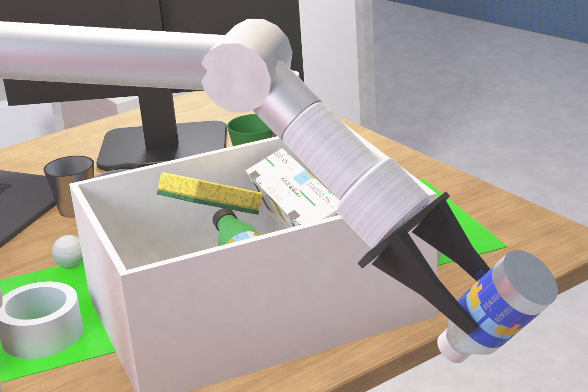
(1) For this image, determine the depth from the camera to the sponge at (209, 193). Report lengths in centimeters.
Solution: 126.1cm
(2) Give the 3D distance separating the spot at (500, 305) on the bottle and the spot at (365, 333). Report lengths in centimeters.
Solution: 45cm
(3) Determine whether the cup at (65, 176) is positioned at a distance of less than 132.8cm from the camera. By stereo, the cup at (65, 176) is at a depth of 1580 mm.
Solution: No
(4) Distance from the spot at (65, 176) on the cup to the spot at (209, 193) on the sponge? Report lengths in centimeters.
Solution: 40.1cm
